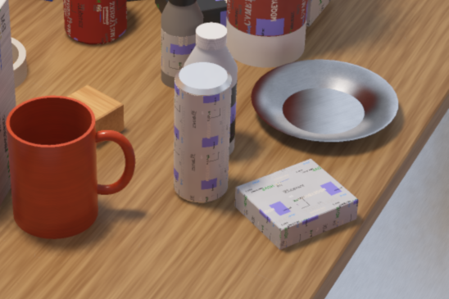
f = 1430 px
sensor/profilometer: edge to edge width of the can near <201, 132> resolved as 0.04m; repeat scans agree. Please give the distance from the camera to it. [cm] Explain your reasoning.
True size = 4.0 cm (as stated)
Edges: (173, 132), (228, 133)
Size in pixels = √((228 - 173)² + (133 - 132)²) = 55 px
Distance = focal length × true size / size in pixels = 1430 × 4.0 / 55 = 104.0 cm
